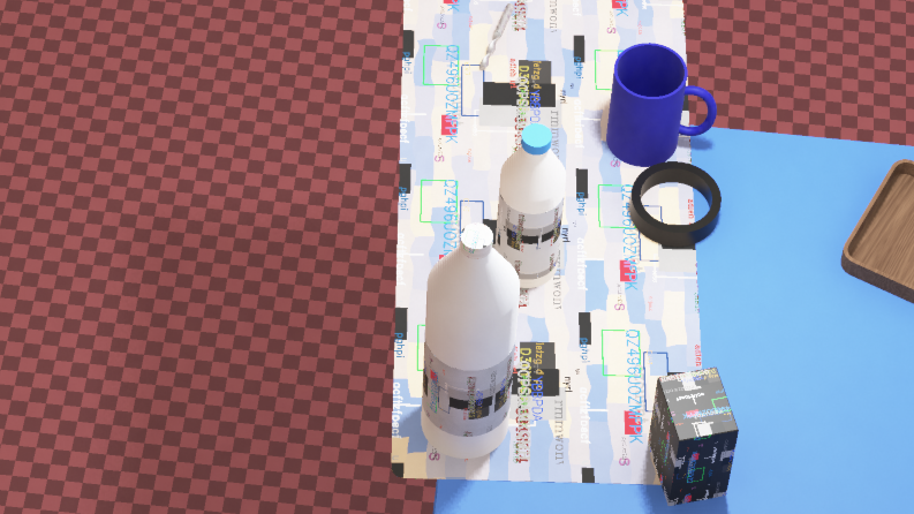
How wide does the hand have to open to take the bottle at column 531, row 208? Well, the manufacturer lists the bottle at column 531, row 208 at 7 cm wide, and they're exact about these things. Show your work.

Actual size ~ 7.0 cm, as given
Answer: 7.0 cm
